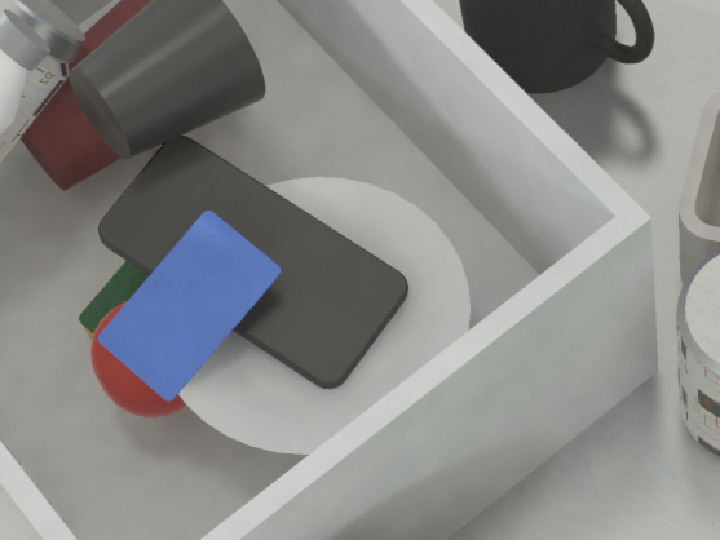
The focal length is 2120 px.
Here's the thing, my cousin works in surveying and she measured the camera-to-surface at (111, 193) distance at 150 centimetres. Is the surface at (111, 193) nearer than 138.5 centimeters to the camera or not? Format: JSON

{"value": false}

